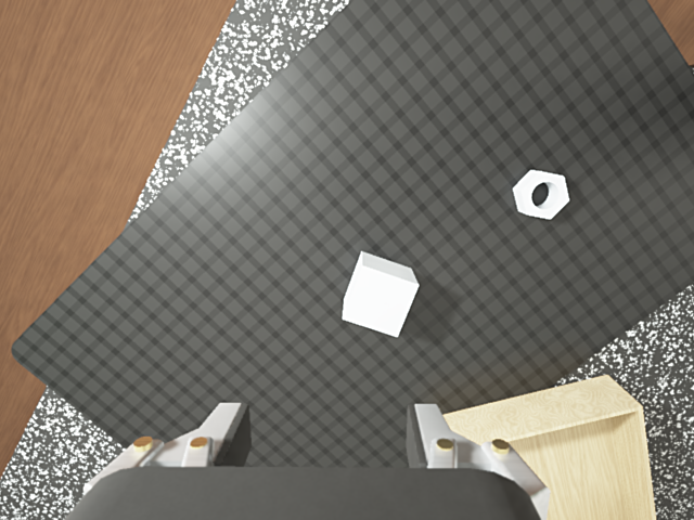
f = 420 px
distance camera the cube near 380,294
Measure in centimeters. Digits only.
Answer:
36.3
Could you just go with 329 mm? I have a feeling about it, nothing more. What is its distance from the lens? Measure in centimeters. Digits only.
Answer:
36.3
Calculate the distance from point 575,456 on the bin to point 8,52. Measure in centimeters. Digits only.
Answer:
148.7
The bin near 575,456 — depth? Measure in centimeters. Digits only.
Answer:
45.7
